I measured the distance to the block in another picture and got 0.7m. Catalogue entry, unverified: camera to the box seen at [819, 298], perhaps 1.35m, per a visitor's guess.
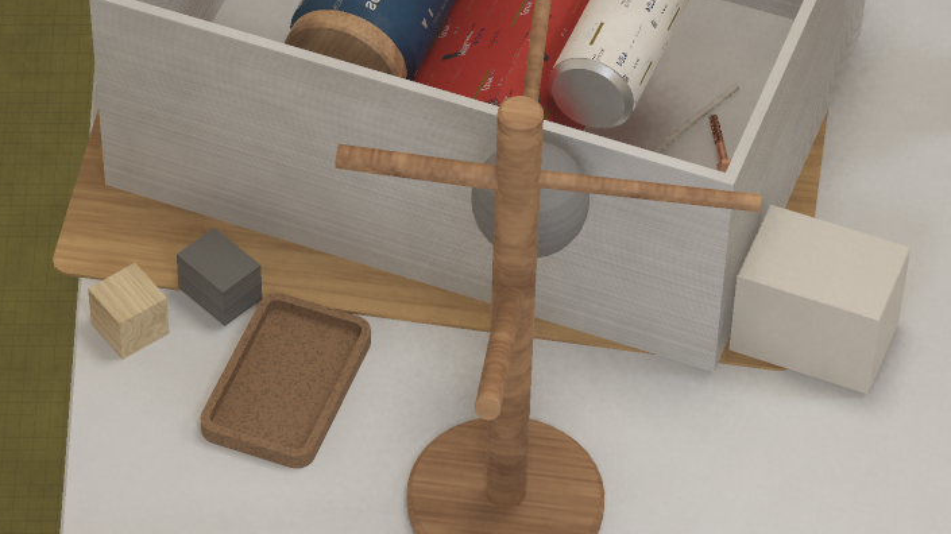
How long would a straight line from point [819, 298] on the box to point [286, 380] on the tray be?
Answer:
0.32m
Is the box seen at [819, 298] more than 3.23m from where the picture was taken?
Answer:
No
